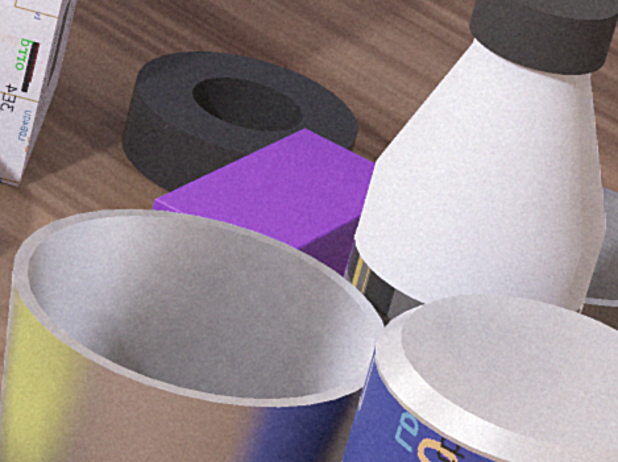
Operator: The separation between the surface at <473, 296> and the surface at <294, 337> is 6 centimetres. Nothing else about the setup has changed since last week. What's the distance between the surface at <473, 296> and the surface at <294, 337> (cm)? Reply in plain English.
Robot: Based on your figure, 6 centimetres.
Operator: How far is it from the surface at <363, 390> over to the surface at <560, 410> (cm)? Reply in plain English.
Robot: It comes to 4 centimetres.
